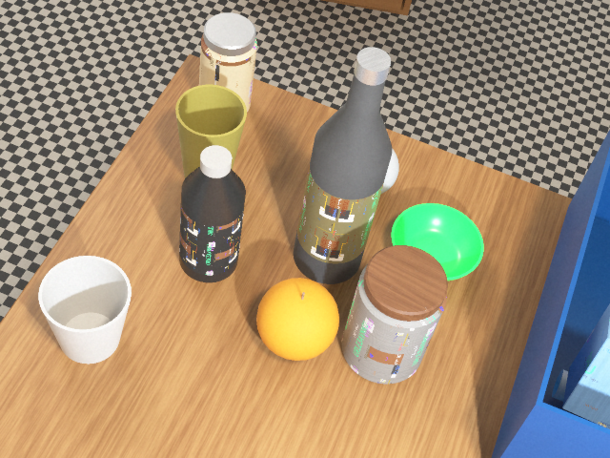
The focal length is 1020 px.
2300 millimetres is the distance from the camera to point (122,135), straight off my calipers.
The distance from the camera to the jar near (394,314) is 924 millimetres.
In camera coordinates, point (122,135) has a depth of 2300 millimetres.
